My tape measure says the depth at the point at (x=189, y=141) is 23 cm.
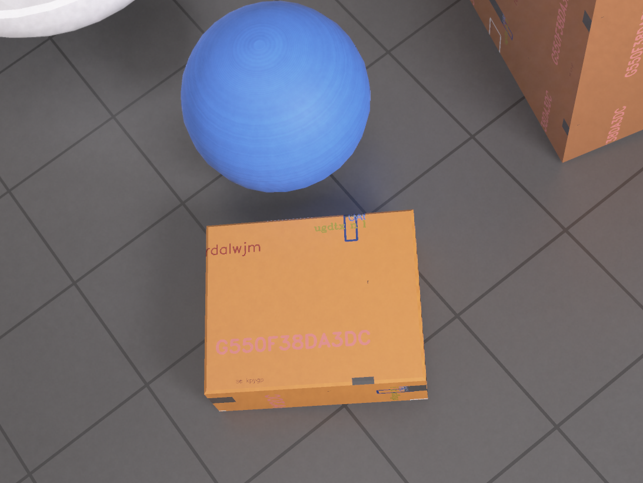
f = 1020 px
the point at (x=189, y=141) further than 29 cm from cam No.
